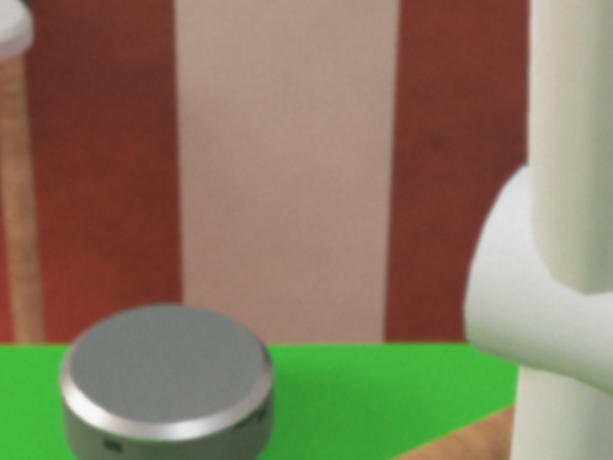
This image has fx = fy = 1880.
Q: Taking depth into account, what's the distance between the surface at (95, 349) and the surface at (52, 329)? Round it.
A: About 126cm.
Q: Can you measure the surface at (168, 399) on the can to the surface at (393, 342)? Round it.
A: About 127cm.
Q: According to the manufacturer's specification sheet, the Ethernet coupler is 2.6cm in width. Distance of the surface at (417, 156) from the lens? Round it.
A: About 230cm.
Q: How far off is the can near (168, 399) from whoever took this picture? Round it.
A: About 73cm.
